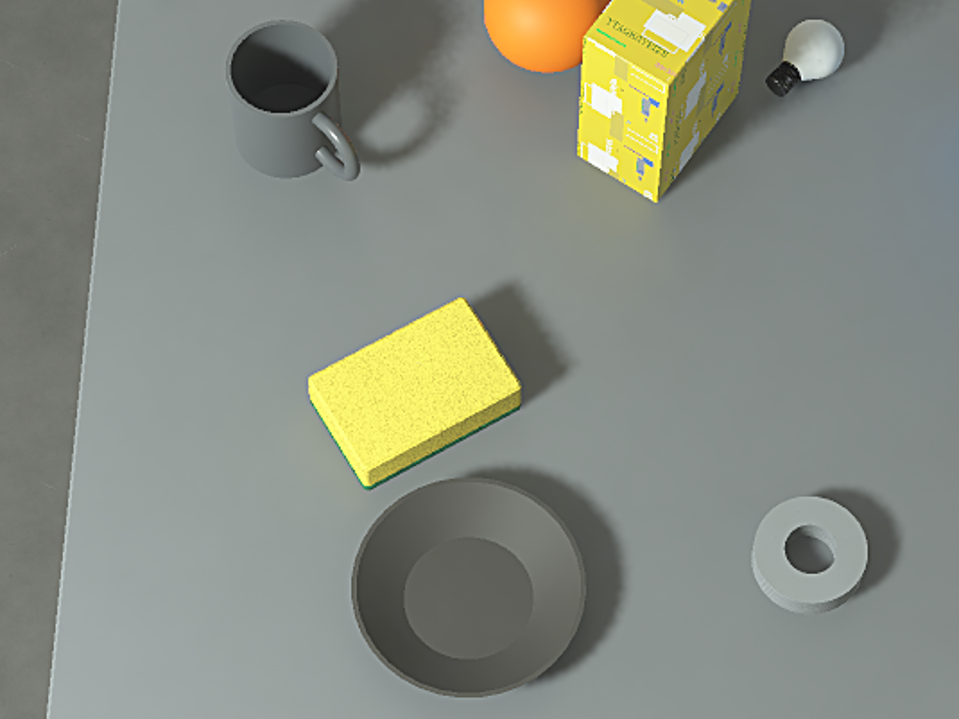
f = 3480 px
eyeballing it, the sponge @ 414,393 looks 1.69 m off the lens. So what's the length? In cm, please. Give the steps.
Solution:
Depth: about 212.8 cm
Edge pixels: (333, 437), (497, 348)
Span in pixels = sqrt((497 - 333)^2 + (437 - 348)^2) = 187 px
Physical span = depth * span in pixels / focal length = 212.8 * 187 / 3480 = 11.4 cm
